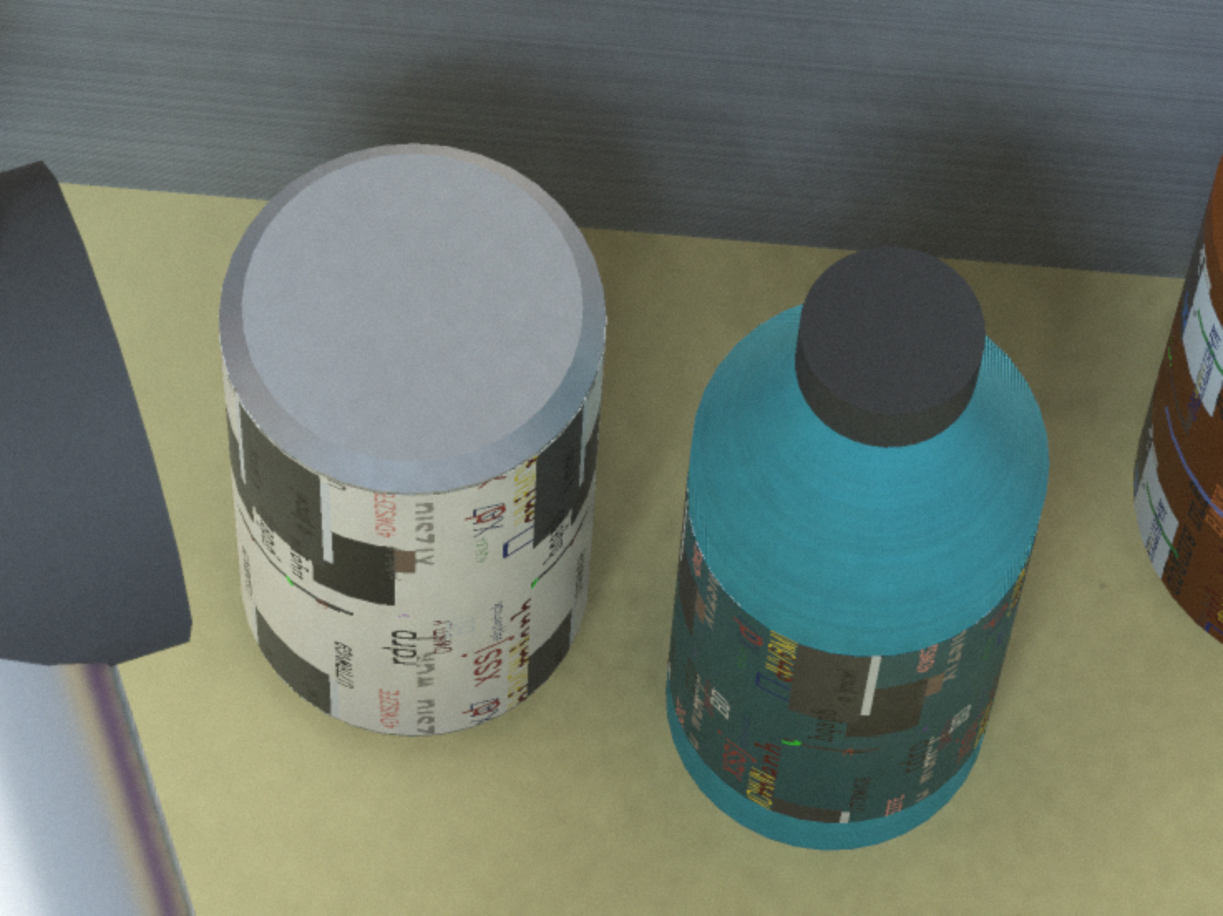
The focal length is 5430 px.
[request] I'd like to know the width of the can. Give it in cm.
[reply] The can: about 6.4 centimetres.
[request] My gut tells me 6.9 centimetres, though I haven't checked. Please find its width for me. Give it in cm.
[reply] Roughly 6.4 centimetres.
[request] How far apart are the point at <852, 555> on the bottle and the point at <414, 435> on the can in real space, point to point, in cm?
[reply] It's about 7.6 centimetres.
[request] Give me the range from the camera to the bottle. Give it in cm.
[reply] It's roughly 89.9 centimetres from the lens.
